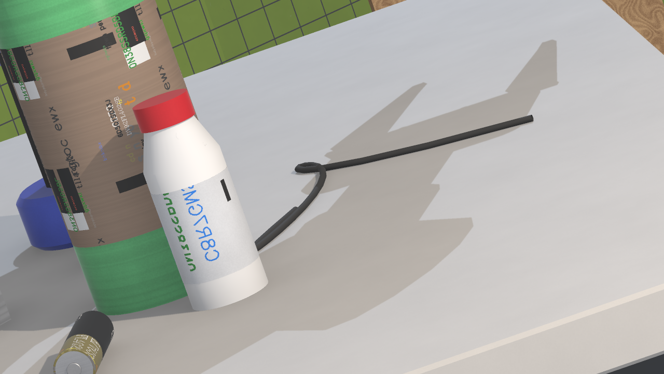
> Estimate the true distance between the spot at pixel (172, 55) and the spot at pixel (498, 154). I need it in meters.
Around 0.2 m.
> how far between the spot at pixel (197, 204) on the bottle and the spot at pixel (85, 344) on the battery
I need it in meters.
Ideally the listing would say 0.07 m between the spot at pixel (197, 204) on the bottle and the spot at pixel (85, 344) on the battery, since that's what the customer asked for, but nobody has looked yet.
Around 0.1 m.
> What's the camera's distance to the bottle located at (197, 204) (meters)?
Around 1.41 m.
